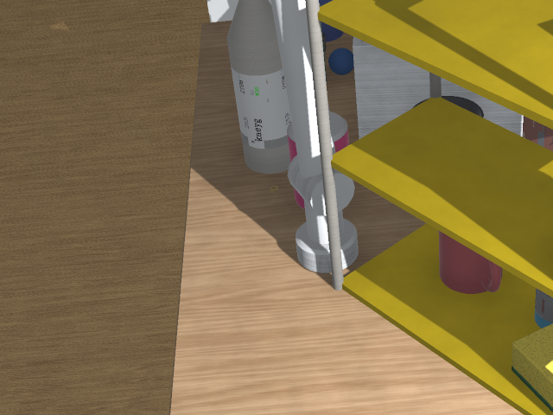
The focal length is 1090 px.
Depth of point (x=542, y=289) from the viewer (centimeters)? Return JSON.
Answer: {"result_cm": 95.6}
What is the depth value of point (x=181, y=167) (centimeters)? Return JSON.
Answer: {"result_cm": 286.6}
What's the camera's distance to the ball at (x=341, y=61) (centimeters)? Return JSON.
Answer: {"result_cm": 158.9}
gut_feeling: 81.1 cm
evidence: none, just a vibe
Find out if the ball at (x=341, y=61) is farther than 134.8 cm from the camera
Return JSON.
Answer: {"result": true}
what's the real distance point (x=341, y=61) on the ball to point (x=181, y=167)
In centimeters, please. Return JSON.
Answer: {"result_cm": 132.6}
